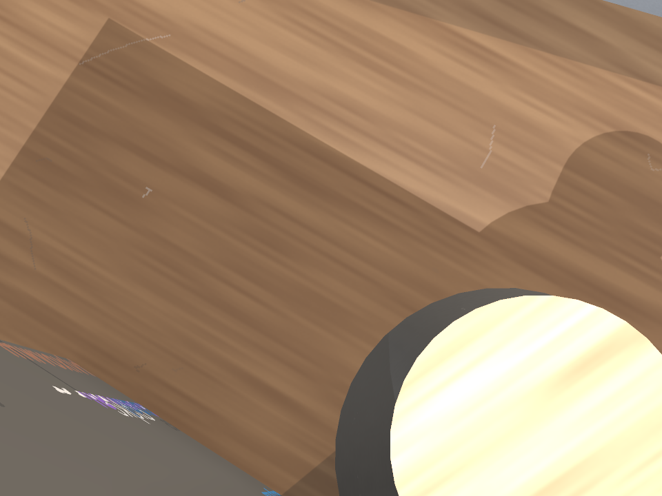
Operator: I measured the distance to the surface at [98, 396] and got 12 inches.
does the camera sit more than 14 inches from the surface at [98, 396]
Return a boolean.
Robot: False
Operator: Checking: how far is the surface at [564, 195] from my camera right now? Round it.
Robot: 14 inches
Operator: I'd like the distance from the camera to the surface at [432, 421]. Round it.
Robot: 4 inches
